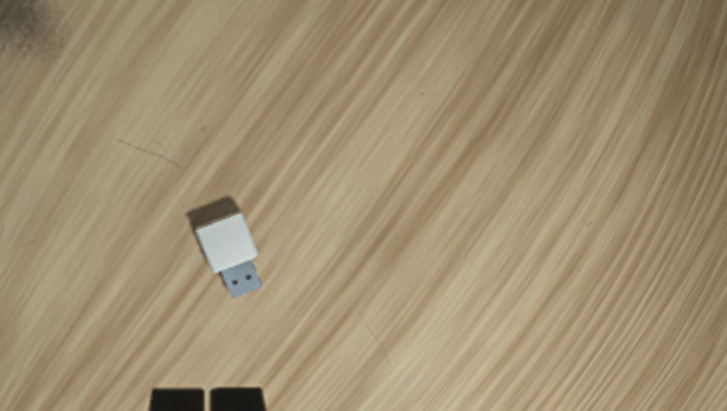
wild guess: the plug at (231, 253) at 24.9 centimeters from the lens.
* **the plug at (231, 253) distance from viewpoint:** 18.7 centimeters.
